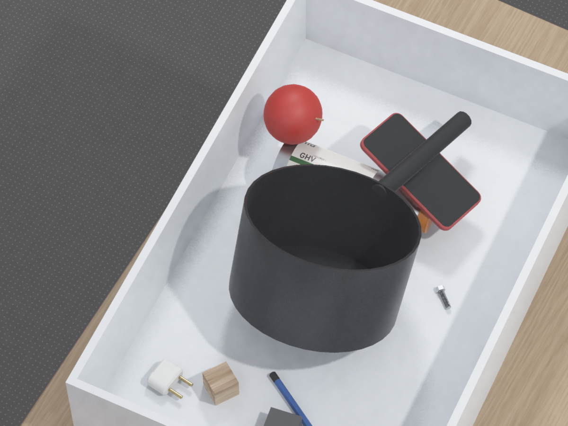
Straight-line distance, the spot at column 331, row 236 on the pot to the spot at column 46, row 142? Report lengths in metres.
Just about 1.27 m.

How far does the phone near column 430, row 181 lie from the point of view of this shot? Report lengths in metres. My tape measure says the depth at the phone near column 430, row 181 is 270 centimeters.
2.7 m, as you mentioned.

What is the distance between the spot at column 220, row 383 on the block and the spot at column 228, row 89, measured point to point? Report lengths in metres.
Straight line: 1.37 m.

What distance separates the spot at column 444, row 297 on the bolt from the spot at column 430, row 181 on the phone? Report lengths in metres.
It comes to 0.13 m.

